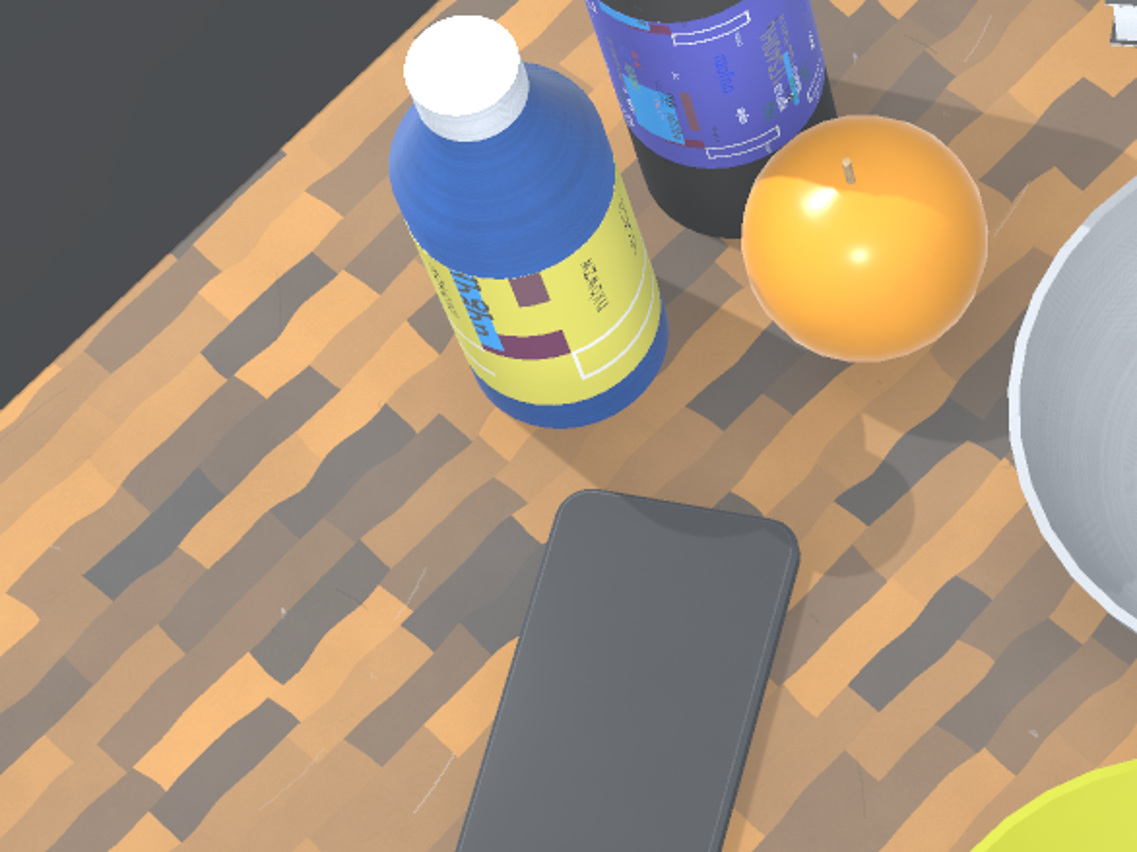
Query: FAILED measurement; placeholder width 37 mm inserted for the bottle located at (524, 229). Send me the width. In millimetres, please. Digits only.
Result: 58
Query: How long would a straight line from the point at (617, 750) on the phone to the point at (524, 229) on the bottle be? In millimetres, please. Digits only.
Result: 147
